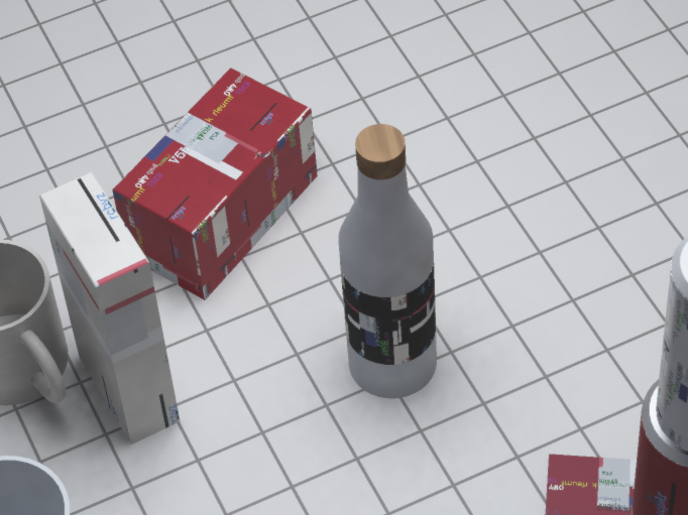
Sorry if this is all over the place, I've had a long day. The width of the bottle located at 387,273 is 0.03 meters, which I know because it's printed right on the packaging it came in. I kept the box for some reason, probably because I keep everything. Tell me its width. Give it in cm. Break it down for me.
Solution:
Real size ≈ 3.0 cm (your figure)
No estimate is needed, so the answer is 3.0 cm.
